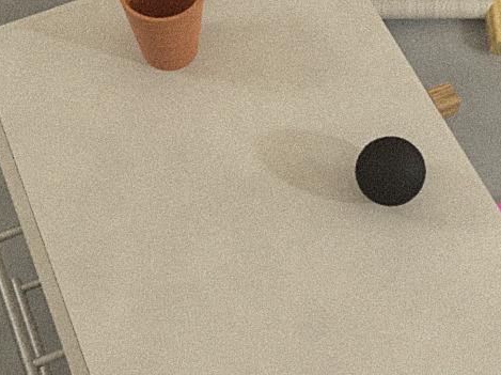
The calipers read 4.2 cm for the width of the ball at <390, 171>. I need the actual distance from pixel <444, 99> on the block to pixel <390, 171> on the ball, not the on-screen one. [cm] A string stretched from pixel <444, 99> on the block to pixel <390, 171> on the ball would measure 28.3 cm.
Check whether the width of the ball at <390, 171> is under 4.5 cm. yes
